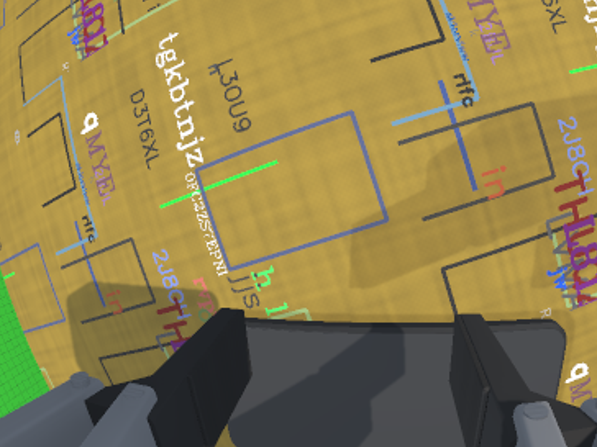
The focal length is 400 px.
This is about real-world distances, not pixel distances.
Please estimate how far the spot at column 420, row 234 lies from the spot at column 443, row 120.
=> 1.7 in
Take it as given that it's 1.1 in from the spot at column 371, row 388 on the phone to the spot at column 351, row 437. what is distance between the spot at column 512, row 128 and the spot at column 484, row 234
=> 1.7 in
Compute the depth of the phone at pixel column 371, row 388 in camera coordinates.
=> 5.9 in
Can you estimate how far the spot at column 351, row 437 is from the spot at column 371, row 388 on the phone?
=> 1.1 in
